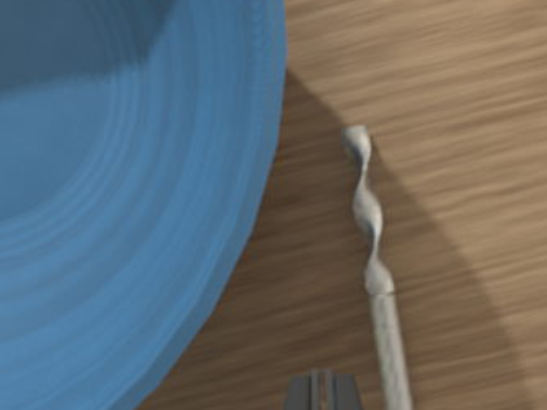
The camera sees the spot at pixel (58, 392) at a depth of 5 inches.
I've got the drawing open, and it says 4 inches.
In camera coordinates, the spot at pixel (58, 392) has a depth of 4 inches.
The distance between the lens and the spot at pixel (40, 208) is 5.1 inches.
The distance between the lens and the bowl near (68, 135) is 5.1 inches.
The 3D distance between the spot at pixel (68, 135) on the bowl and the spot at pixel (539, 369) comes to 4.4 inches.
